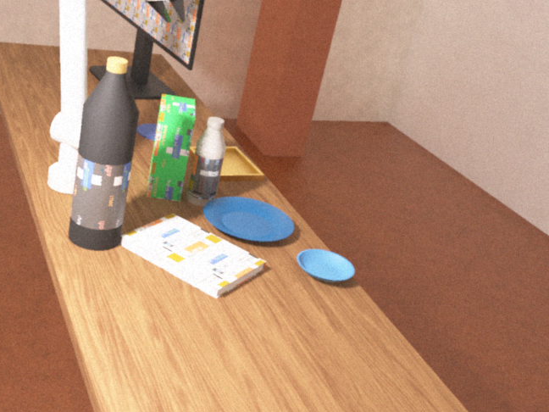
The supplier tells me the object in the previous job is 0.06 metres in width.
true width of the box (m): 0.06
